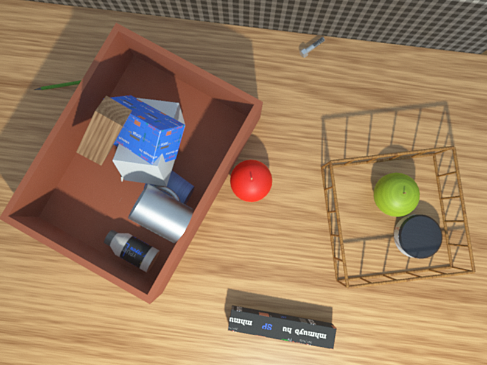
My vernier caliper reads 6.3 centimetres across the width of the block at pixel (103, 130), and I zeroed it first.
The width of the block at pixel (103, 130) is 6.3 centimetres.
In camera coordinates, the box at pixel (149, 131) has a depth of 97.8 centimetres.
